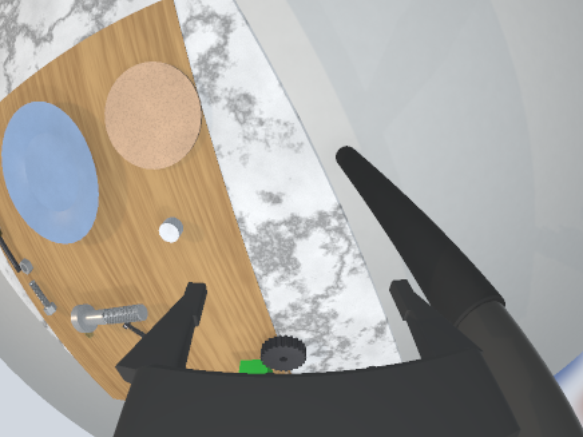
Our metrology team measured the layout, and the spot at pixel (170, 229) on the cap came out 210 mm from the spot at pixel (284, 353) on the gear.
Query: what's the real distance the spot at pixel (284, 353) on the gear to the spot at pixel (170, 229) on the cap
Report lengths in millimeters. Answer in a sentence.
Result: I get 210 mm.
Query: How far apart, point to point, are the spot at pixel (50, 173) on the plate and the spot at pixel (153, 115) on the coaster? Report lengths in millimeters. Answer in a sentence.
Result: It comes to 159 mm.
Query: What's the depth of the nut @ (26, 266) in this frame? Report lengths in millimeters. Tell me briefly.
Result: 290 mm.
